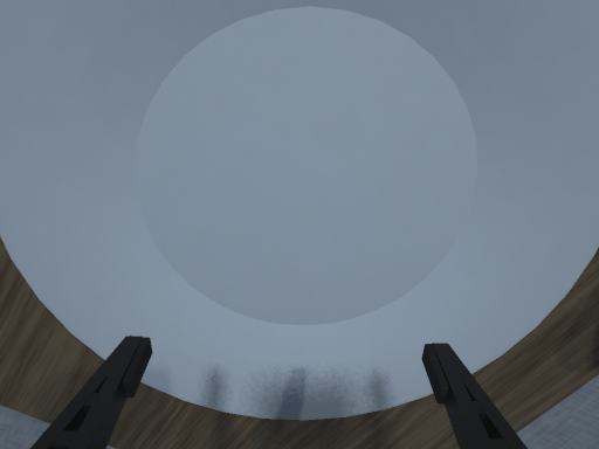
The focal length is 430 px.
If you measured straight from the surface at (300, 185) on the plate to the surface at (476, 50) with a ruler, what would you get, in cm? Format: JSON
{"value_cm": 8.6}
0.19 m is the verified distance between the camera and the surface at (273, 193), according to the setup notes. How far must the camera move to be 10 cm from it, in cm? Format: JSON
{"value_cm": 9}
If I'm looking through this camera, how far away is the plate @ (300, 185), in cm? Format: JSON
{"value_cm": 18.8}
